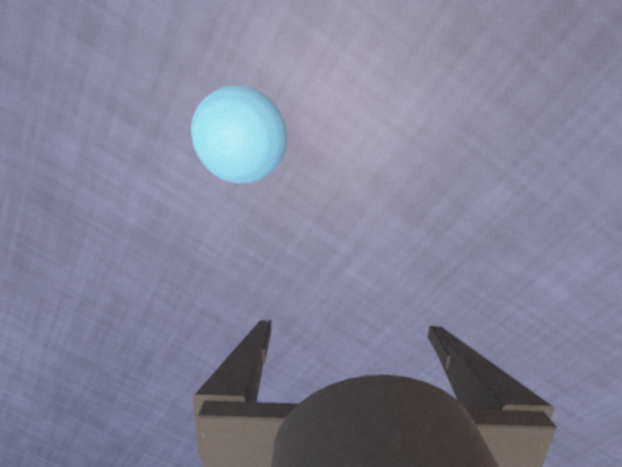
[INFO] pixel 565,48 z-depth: 12.6 cm
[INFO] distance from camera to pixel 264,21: 13.3 cm
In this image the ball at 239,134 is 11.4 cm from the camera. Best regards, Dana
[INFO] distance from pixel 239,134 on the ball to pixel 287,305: 11.2 cm
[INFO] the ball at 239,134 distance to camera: 11.4 cm
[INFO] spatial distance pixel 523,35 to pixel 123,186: 20.1 cm
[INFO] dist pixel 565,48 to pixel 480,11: 3.8 cm
